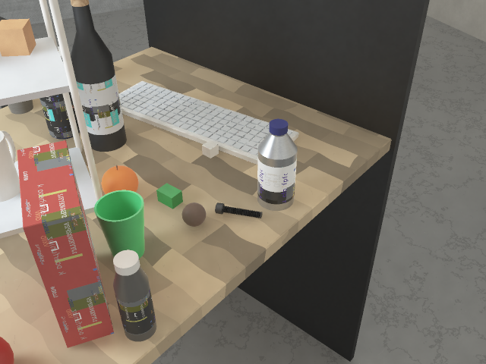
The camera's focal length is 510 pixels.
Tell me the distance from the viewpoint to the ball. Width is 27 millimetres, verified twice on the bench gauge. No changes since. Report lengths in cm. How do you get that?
Actual size = 2.7 cm (your figure)
Endpoints: (182, 214), (205, 214)
Size in pixels = 205 - 182 = 23 px
Distance = focal length * actual size / size in pixels = 510 * 2.7 / 23 = 59.9 cm
